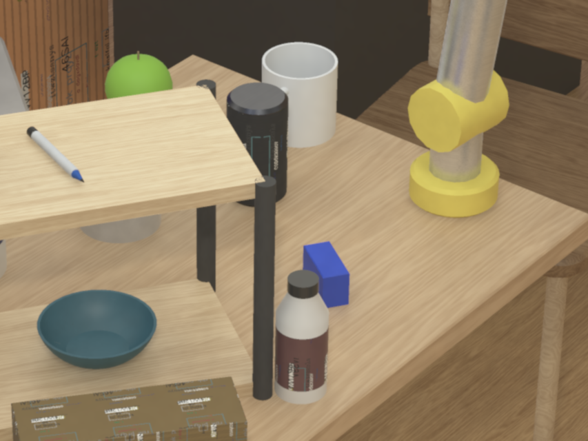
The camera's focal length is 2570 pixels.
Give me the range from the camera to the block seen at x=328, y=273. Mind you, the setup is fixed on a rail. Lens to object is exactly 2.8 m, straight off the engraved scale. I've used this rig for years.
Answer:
2.8 m.
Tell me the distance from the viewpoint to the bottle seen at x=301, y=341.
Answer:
Approx. 2.63 m.
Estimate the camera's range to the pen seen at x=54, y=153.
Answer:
Approx. 2.56 m.
